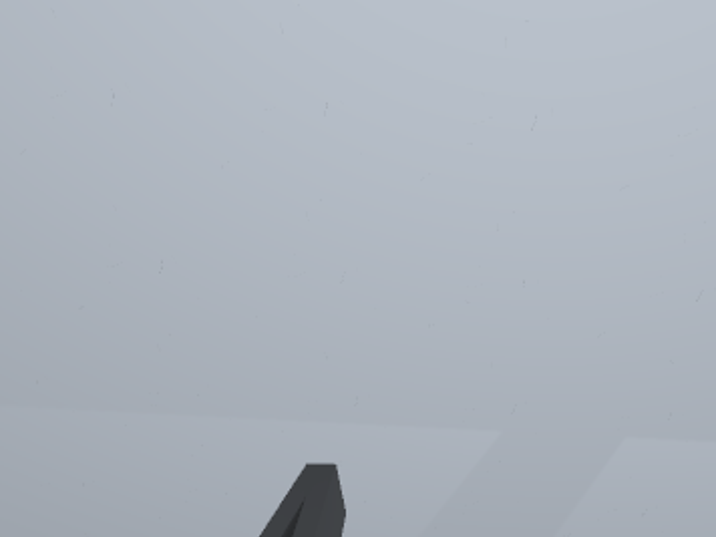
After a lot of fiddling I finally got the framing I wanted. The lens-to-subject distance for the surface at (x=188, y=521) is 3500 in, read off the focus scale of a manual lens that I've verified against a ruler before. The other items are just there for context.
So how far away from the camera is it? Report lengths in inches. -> I think there's been a mix-up: it looks like 59.1 in, not 3500 in.
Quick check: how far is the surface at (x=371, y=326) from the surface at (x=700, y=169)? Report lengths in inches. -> Around 19.9 in.
